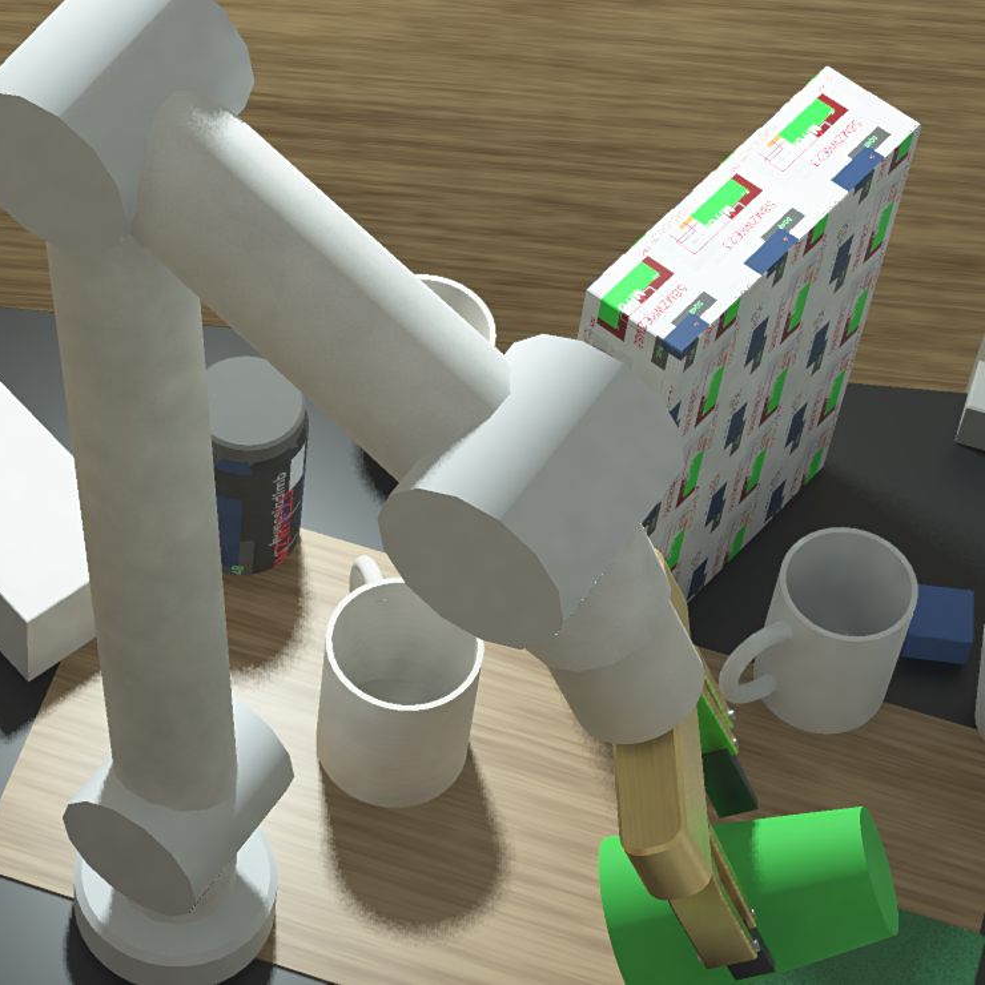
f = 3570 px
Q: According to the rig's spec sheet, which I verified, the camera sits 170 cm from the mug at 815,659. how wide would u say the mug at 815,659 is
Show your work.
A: Distance from the camera ≈ 170.0 cm (from the question)
Edges: (770, 605), (897, 655)
Span in the image = √((897 − 770)² + (655 − 605)²) = 136 px
Physical span = distance from the camera × span in the image ÷ focal length = 170.0 × 136 ÷ 3570 = 6.5 cm
